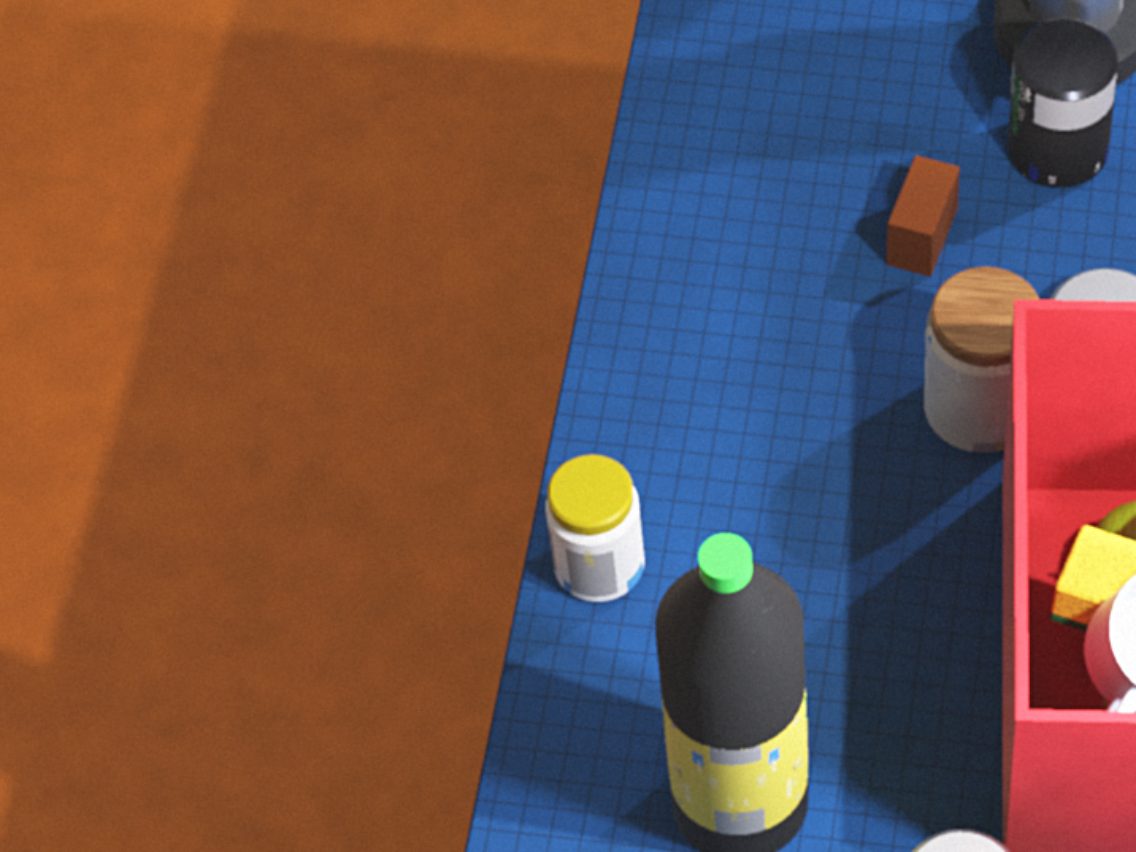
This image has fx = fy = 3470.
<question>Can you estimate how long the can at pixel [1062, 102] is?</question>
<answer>Approximately 0.4 ft.</answer>
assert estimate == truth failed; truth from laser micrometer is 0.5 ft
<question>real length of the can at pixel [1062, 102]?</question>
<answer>0.5 ft.</answer>
